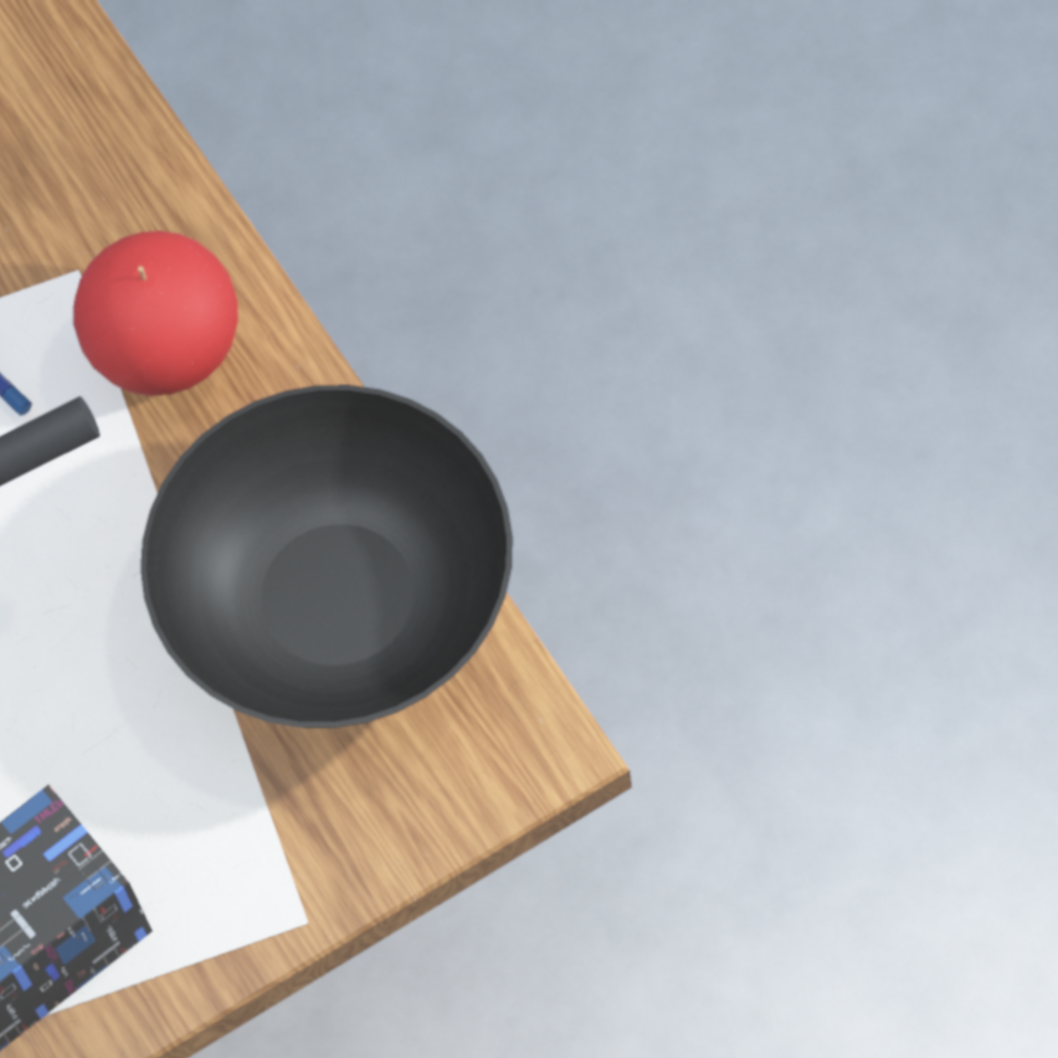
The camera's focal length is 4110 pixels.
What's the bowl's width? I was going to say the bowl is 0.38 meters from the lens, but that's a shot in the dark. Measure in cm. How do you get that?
Distance from the camera ≈ 200.0 cm
Edges: (141, 556), (511, 556)
Span in pixels = 511 - 141 = 370 px
True span = distance from the camera * span in pixels / focal length = 200.0 * 370 / 4110 = 18.0 cm
